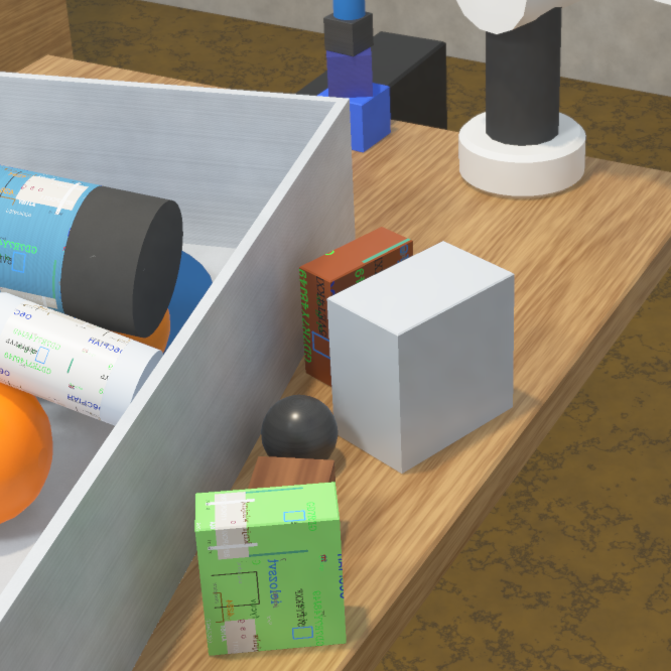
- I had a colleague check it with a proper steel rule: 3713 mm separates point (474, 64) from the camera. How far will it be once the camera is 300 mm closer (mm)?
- 3413 mm
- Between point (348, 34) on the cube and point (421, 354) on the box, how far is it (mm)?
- 421 mm
